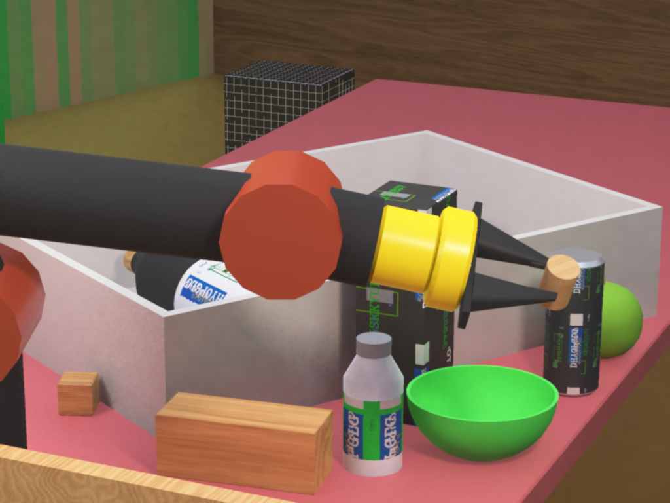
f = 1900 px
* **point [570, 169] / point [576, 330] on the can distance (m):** 0.8
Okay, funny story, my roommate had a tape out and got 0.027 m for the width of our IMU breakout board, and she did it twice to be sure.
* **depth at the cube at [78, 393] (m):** 1.7
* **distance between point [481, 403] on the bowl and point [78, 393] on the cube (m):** 0.4
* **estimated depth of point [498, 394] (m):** 1.7
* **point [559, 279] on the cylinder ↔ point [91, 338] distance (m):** 0.5
